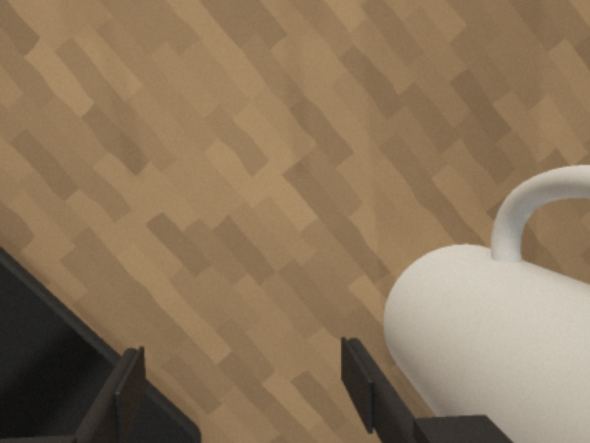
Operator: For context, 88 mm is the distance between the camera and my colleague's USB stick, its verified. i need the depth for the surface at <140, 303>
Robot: 183 mm
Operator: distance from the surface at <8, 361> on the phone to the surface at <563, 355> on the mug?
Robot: 201 mm
